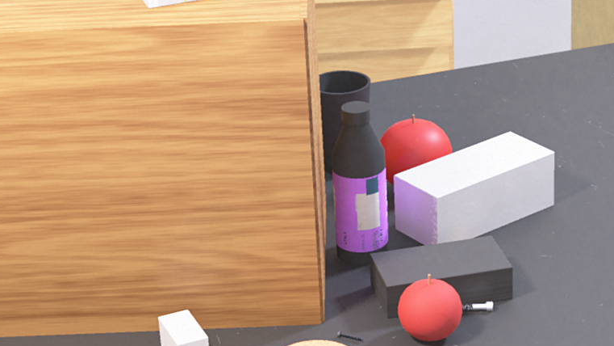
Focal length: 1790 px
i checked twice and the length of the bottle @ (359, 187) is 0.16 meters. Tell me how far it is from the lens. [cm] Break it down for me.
Actual size ≈ 16.0 cm (from the question)
Endpoints: (355, 101), (363, 264)
Apparent size = √((363 − 355)² + (264 − 101)²) = 163 px
Distance from the camera = focal length × actual size / apparent size = 1790 × 16.0 / 163 = 175.7 cm
